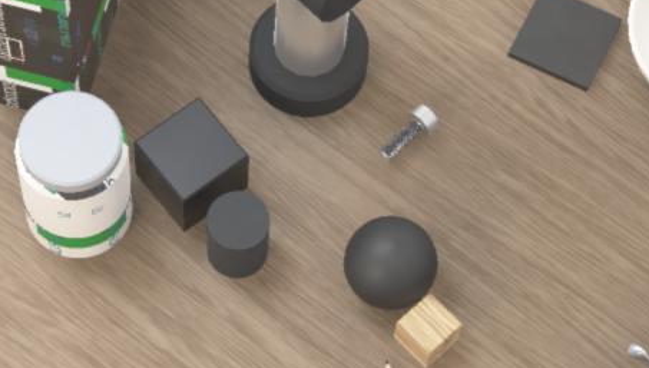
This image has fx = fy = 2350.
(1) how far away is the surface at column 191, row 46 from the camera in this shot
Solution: approximately 1.76 metres
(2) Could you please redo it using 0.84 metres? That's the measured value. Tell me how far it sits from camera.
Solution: 0.84 metres
